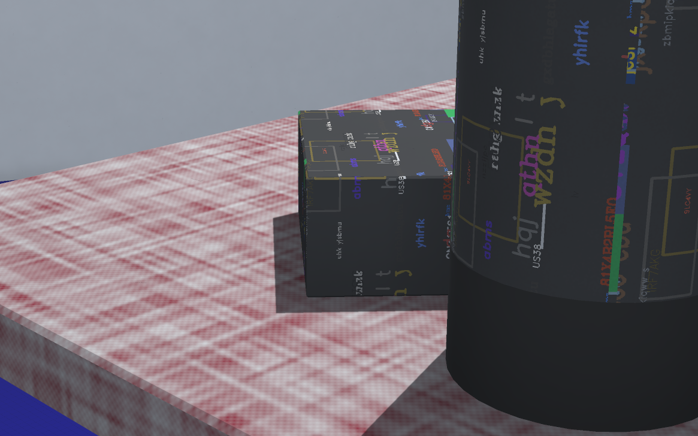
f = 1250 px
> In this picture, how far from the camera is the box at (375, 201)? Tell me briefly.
Around 44.1 cm.
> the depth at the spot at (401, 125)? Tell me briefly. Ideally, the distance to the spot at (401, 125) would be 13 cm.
Close to 50.6 cm.
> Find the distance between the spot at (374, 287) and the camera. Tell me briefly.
Approximately 45.1 cm.
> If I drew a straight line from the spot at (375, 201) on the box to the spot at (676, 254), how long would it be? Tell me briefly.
They're about 12.7 cm apart.
